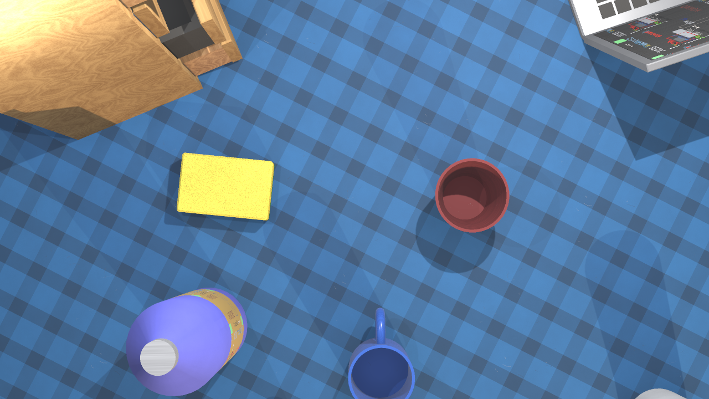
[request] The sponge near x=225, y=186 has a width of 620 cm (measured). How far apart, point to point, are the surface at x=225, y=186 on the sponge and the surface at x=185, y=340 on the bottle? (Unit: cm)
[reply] 28.6 cm
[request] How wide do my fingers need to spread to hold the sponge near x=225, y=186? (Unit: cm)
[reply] Roughly 6.6 cm. The 620 cm figure must have the wrong number or unit.
